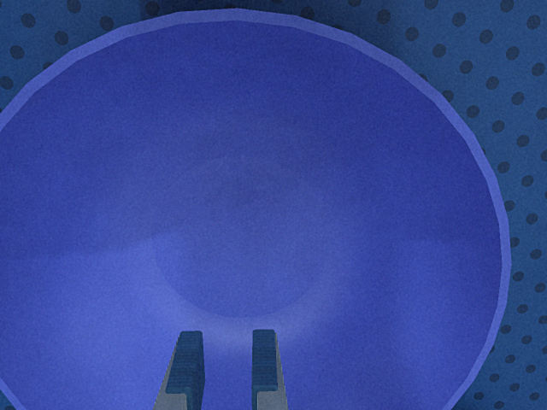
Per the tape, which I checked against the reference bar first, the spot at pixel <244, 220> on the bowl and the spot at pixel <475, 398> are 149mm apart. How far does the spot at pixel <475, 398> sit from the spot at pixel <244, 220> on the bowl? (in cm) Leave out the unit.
14.9

